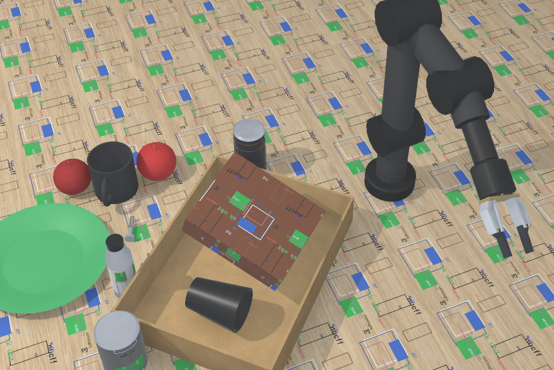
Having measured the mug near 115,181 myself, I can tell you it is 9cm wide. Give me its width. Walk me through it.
Actual size ≈ 9.0 cm, as given
No estimate is needed, so the answer is 9.0 cm.
